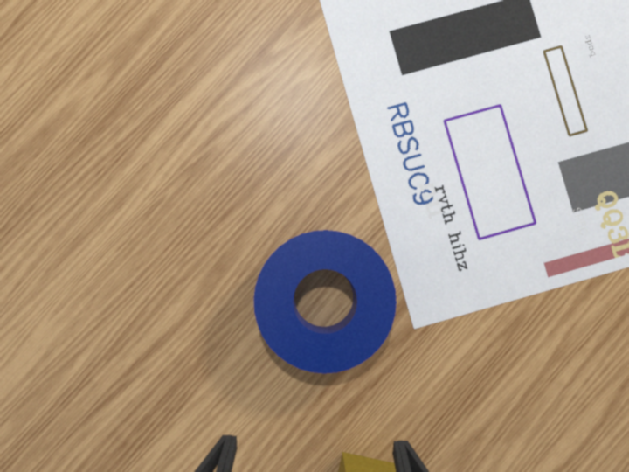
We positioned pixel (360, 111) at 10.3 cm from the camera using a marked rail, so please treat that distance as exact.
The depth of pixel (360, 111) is 10.3 cm.
